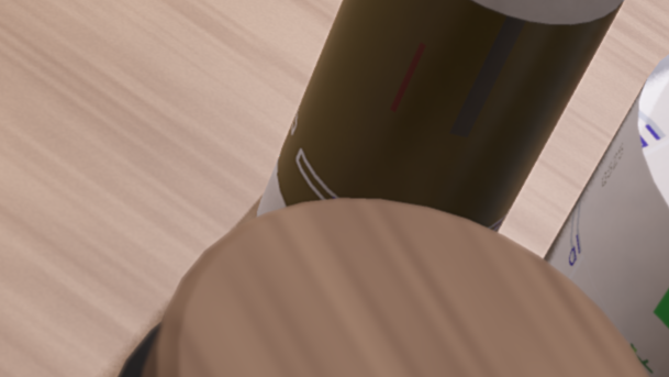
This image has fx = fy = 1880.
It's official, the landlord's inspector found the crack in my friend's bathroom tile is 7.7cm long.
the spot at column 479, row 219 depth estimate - 34.6cm
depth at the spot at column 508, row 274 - 24cm
